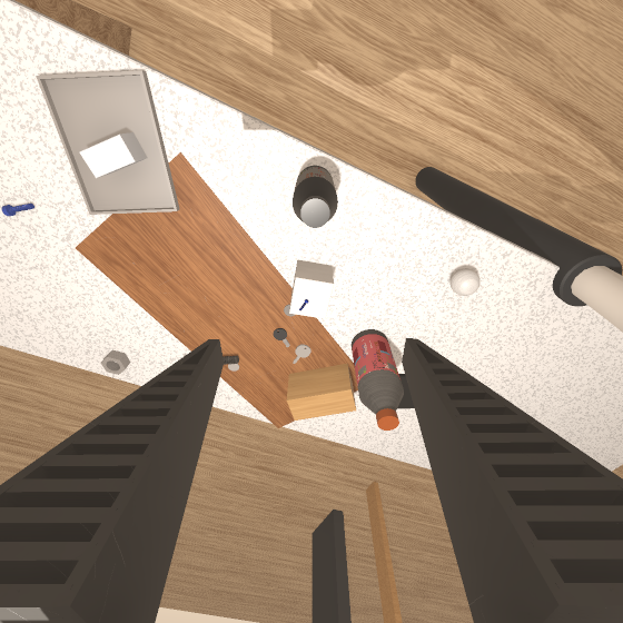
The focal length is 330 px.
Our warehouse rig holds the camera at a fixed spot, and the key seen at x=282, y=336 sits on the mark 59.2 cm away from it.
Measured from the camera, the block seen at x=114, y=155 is 40.4 cm away.
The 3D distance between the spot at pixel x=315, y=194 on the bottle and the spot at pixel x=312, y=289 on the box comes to 15.6 cm.
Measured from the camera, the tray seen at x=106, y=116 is 41.4 cm away.
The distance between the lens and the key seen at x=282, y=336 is 59.2 cm.
